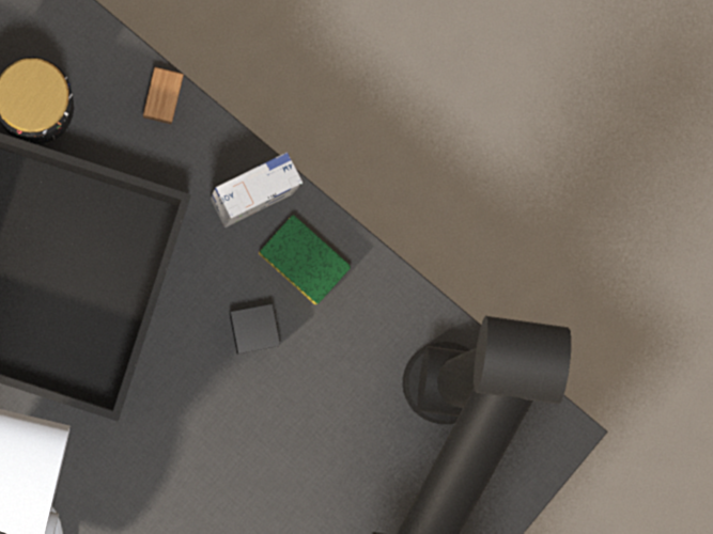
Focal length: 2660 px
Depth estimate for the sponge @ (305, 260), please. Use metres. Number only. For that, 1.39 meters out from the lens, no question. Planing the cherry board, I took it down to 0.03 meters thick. 1.39
